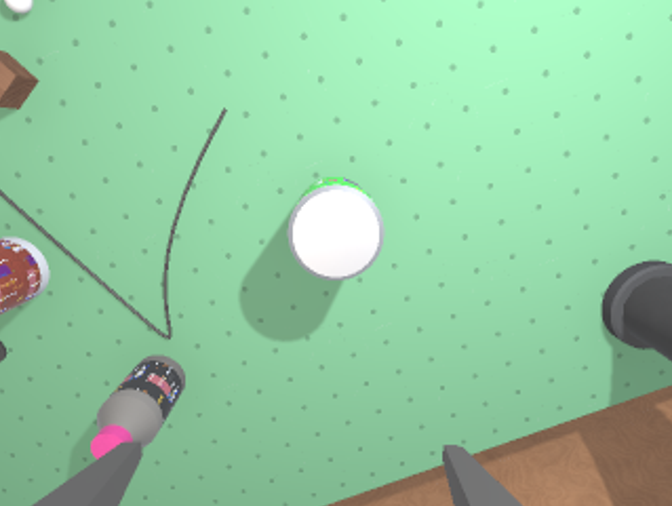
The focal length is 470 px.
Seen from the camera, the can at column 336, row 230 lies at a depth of 0.361m.
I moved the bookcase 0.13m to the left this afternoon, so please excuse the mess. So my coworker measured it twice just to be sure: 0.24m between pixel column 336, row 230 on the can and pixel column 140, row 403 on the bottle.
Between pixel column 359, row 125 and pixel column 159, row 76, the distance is 0.188m.
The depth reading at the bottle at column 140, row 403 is 0.415m.
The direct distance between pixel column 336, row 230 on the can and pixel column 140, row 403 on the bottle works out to 0.24m.
